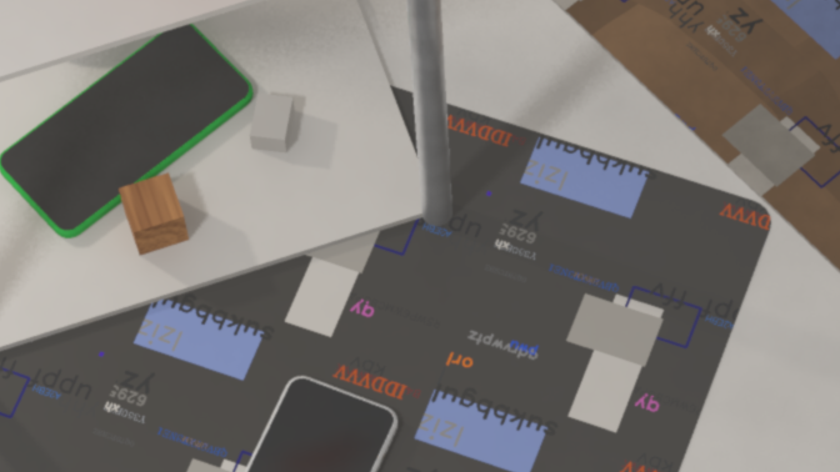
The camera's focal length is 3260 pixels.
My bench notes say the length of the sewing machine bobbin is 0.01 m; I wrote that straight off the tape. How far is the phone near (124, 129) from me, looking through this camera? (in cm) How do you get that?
Real size ≈ 14.9 cm
Opposite edges: (28, 203), (222, 53)
Apparent size = √((222 - 28)² + (203 - 53)²) = 245 px
Distance = focal length × real size / apparent size = 3260 × 14.9 / 245 = 198.3 cm
